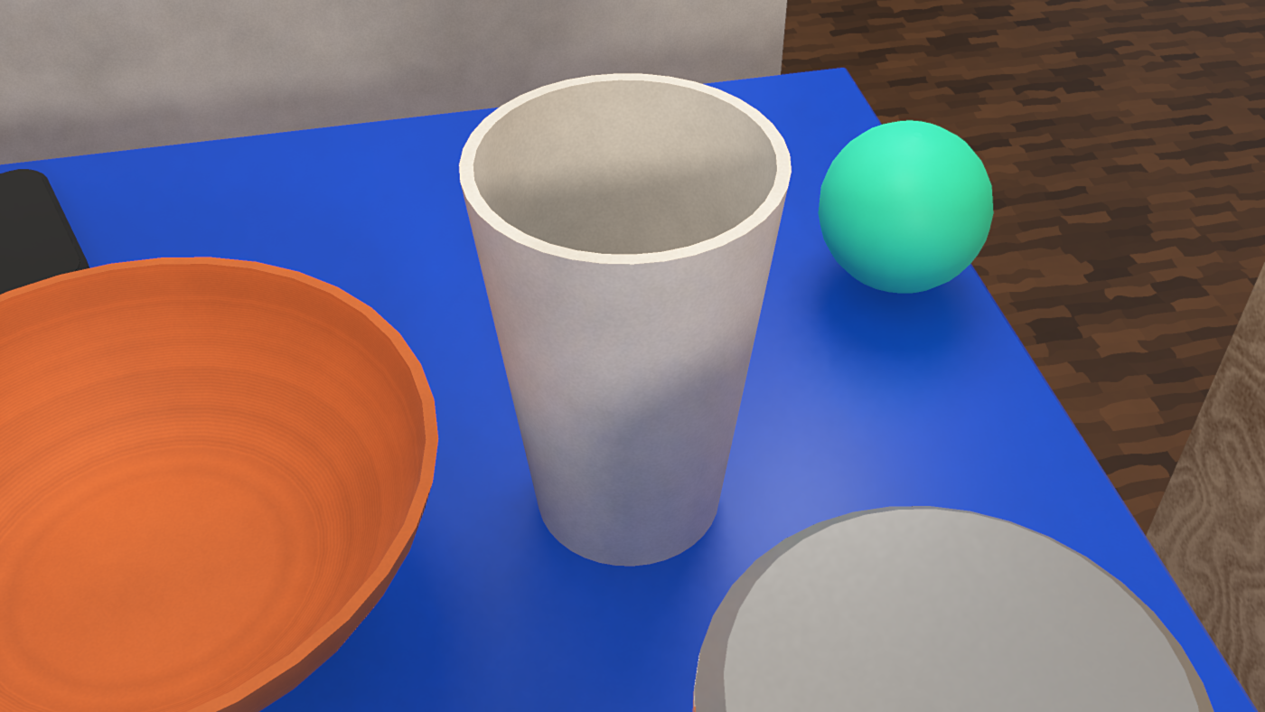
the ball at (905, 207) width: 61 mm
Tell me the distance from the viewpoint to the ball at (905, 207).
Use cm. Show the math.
Physical size: about 6.1 cm (from the question)
Opposite edges: (819, 207), (992, 207)
Size in the image = 992 - 819 = 173 px
Focal length: about 1260 px
Depth = focal length * physical size / size in the image = 1260 * 6.1 / 173 = 44.4 cm
